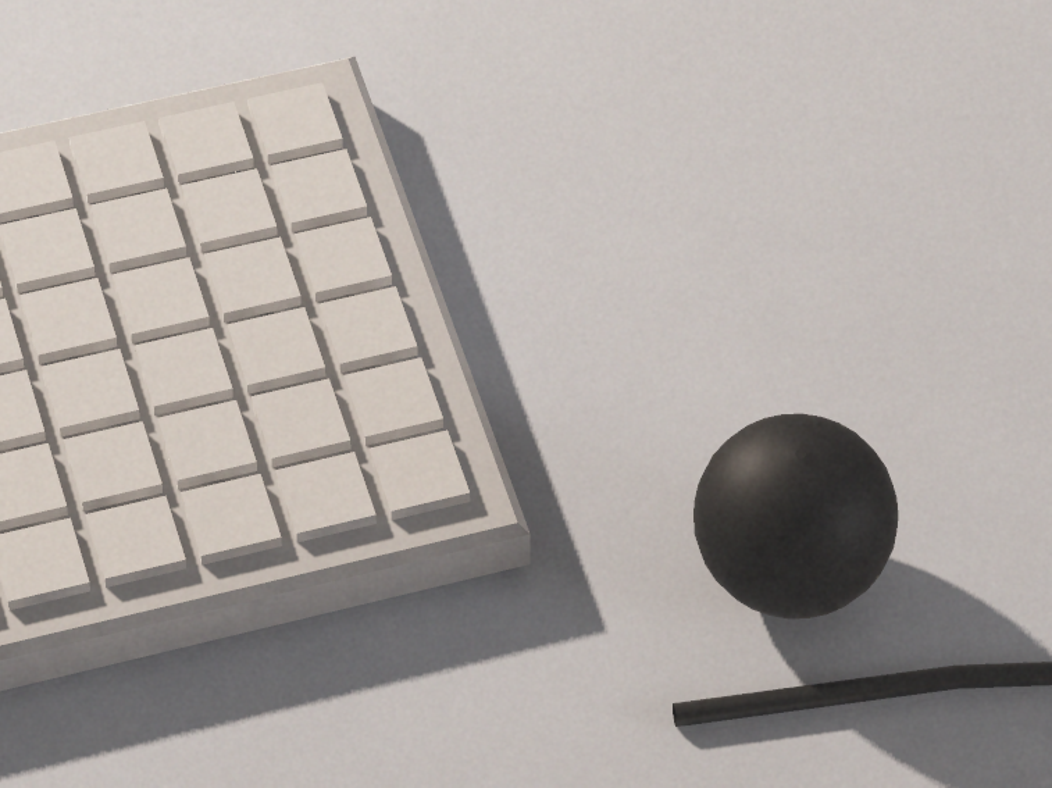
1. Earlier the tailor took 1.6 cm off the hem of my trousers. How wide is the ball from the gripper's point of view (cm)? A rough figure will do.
Measured across, the ball comes to 4 cm.
